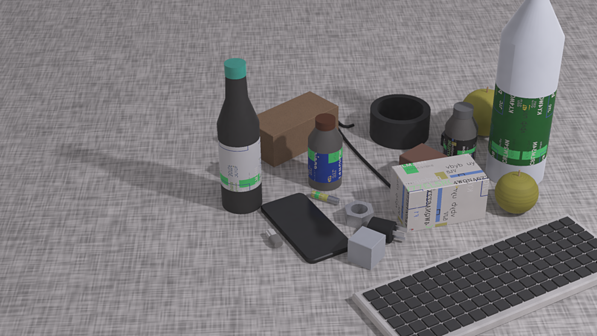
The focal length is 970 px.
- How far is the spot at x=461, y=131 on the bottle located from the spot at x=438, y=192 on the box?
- 0.14 m
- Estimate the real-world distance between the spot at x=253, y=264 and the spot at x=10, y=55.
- 0.8 m
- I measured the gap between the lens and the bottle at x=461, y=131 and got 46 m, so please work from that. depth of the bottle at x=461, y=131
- Roughly 1.44 m. The 46 m figure must have the wrong number or unit.
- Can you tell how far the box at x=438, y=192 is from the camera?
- 1.34 m
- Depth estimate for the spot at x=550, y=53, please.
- 1.33 m
